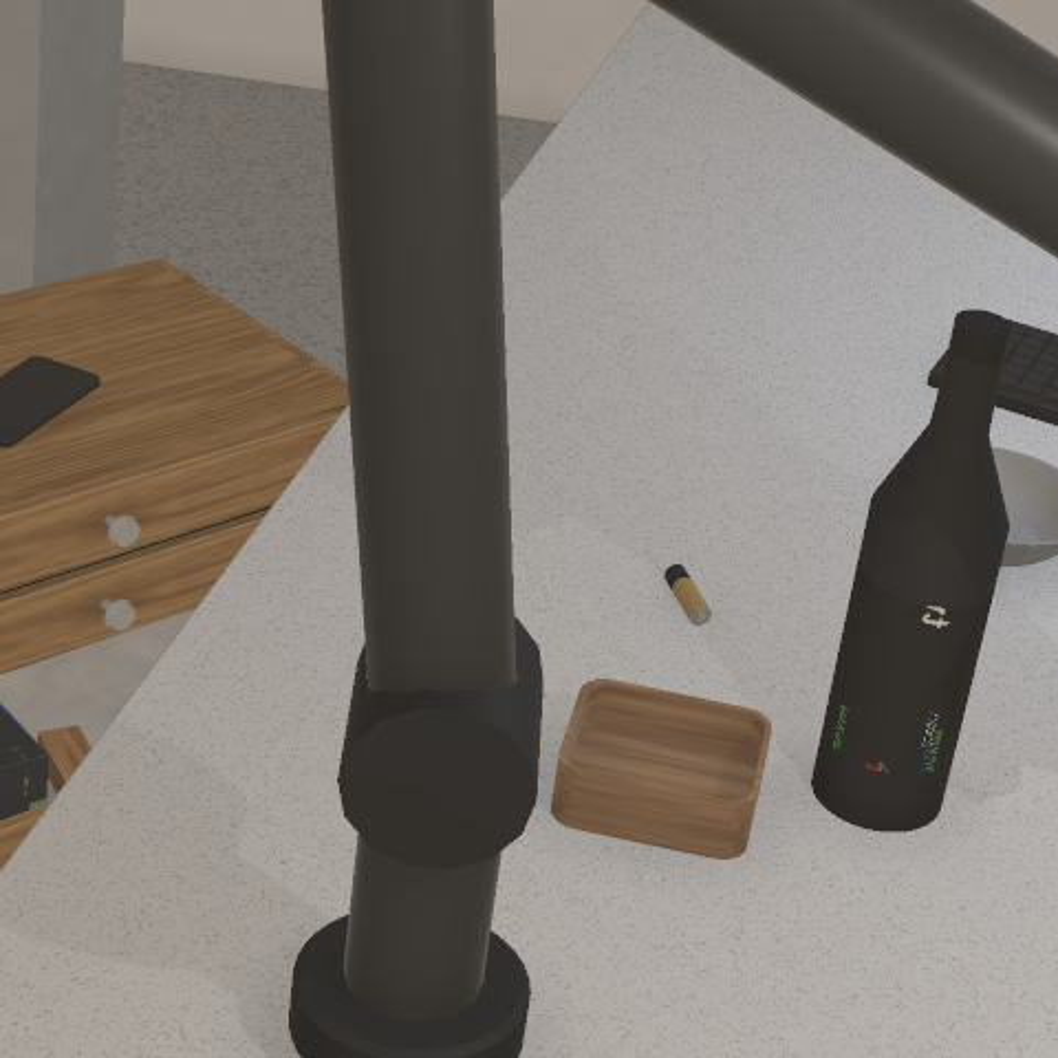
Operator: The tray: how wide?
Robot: Approximately 0.12 meters.
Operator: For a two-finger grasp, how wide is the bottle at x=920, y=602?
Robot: Approximately 0.07 meters.
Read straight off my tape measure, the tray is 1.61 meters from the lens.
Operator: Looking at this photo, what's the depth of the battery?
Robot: Approximately 1.77 meters.
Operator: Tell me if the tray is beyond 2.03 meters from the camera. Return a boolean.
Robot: False
